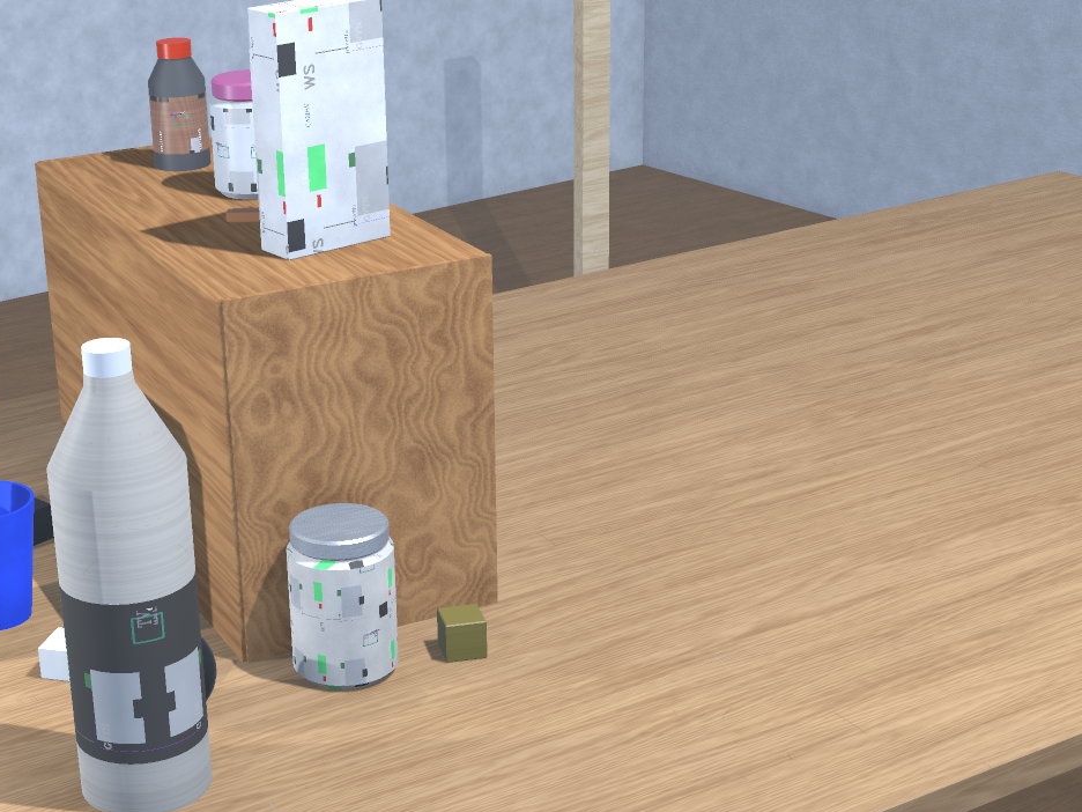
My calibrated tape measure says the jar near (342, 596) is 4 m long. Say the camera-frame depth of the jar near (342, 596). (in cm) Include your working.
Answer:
4 m can't be right, so I'll go by the picture.
Actual size ~ 13.4 cm
Edge pixels: (338, 503), (345, 688)
Apparent size = sqrt((345 - 338)**2 + (688 - 503)**2) = 185 px
Focal length ~ 1990 px
Distance from the camera = focal length * actual size / apparent size = 1990 * 13.4 / 185 = 144.1 cm
